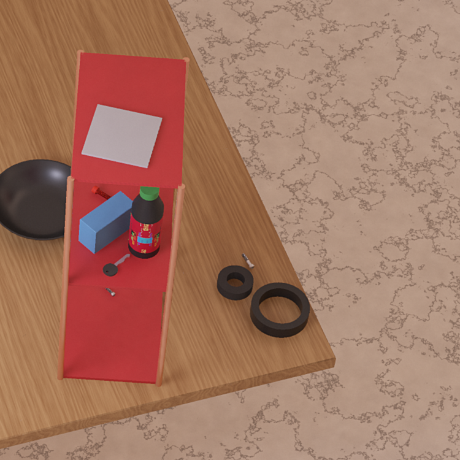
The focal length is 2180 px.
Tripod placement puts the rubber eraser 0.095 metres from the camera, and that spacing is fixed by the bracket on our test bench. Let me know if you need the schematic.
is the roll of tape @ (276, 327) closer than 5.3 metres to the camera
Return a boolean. true
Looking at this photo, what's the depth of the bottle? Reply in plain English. I'd estimate 3.4 metres.
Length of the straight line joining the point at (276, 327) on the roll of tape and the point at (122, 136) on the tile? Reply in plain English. Looks like 0.6 metres.
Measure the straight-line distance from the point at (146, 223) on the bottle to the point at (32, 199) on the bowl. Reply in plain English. Close to 0.5 metres.
